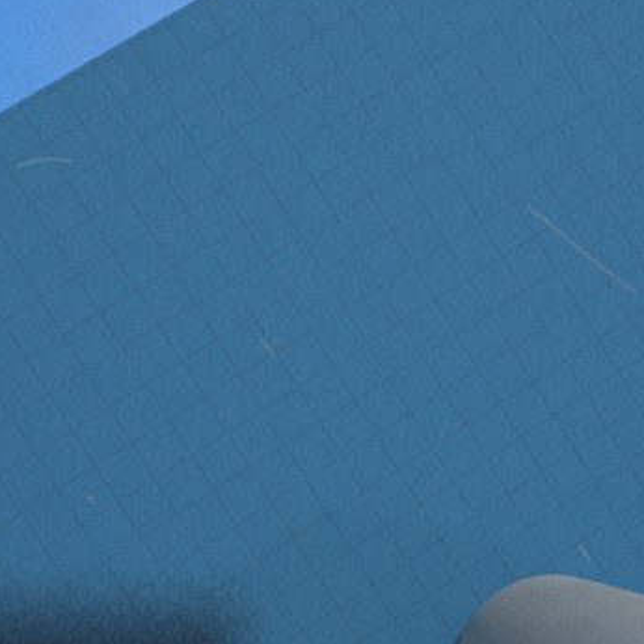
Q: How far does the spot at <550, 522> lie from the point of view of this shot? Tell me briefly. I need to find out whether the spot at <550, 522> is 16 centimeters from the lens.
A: In camera coordinates, the spot at <550, 522> has a depth of 22.2 centimeters.
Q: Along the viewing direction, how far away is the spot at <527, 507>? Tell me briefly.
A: Relative to the camera, the spot at <527, 507> sits at a depth of 22.1 centimeters.
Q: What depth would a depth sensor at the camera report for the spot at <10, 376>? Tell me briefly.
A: The depth of the spot at <10, 376> is 20.8 centimeters.
